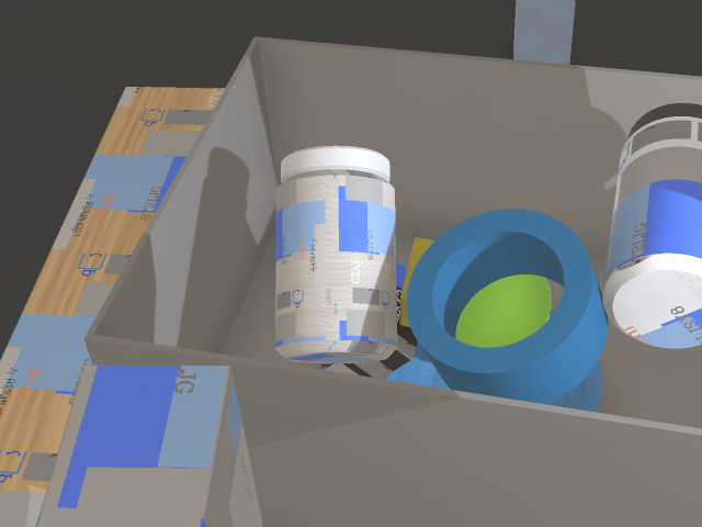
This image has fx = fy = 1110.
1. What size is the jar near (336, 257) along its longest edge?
It's about 133 mm long.
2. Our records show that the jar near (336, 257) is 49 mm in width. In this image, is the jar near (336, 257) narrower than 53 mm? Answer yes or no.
yes
